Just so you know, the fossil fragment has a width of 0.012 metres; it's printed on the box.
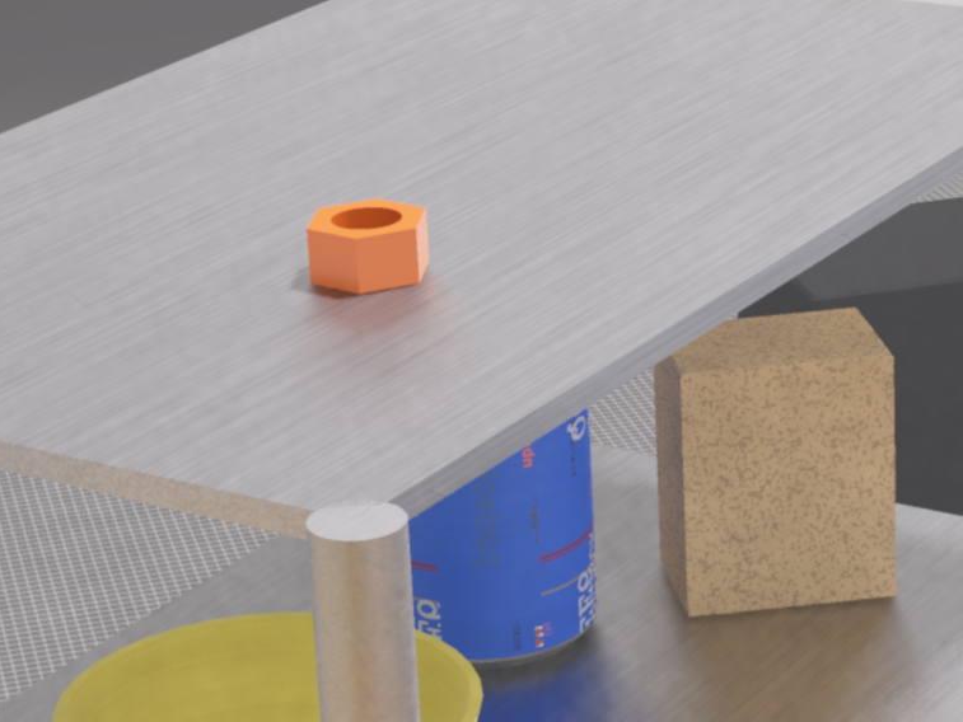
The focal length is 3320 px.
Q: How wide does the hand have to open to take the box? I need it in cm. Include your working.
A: Distance from the camera ≈ 96.8 cm
Edge pixels: (656, 466), (893, 458)
Size in pixels = √((893 - 656)² + (466 - 458)²) = 237 px
Physical size = distance from the camera × size in pixels / focal length = 96.8 × 237 / 3320 = 6.9 cm
